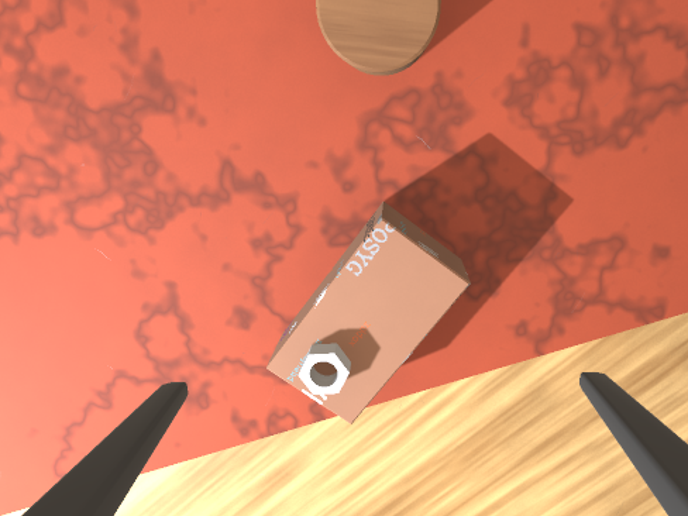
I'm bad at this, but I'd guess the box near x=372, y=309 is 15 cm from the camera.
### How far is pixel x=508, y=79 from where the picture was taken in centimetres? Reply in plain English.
Depth: 24.5 cm.

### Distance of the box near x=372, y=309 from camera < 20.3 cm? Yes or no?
No.

